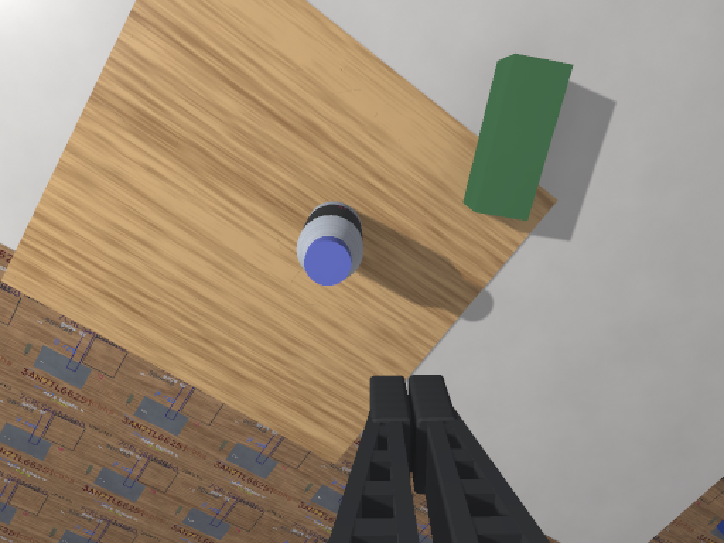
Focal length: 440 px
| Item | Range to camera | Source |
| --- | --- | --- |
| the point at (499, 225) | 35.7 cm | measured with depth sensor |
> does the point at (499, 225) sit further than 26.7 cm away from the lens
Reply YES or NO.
YES
